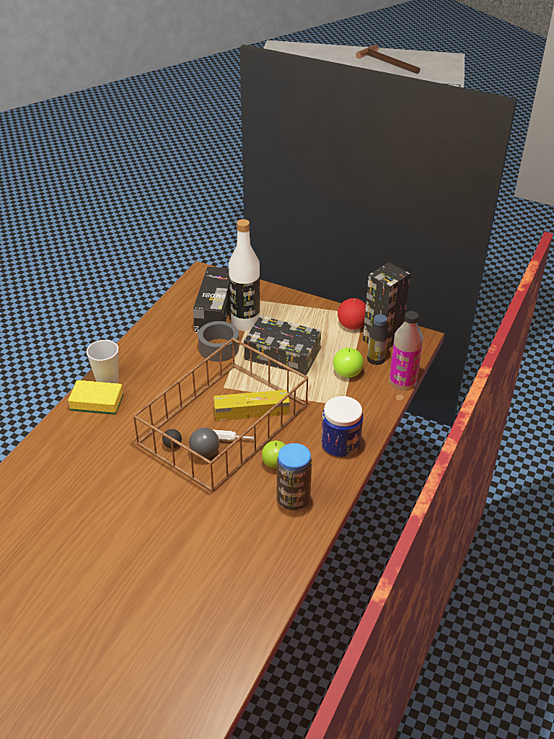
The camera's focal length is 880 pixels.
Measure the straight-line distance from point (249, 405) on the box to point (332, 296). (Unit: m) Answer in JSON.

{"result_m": 0.86}

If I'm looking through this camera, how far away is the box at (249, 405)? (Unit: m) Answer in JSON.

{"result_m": 2}

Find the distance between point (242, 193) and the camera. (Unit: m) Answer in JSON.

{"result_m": 3.98}

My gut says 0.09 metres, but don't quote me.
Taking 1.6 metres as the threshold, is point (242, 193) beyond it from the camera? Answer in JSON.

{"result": true}

